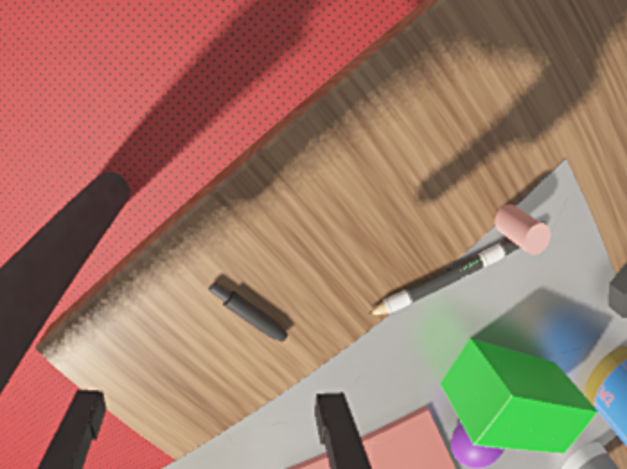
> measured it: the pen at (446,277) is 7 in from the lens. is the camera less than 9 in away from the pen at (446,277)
Yes
